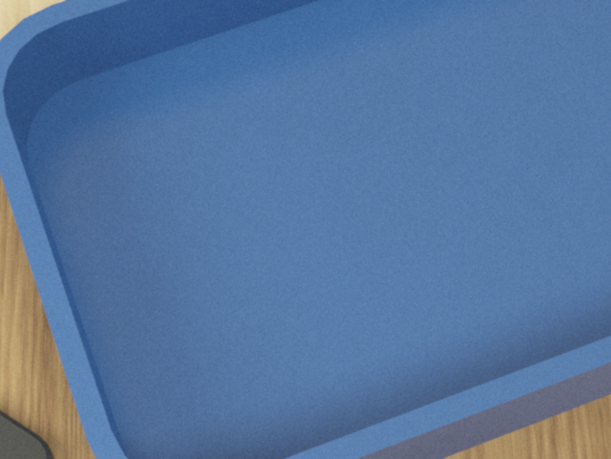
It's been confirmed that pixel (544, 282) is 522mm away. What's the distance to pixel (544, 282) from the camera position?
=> Measured from the camera, pixel (544, 282) is 522mm away.
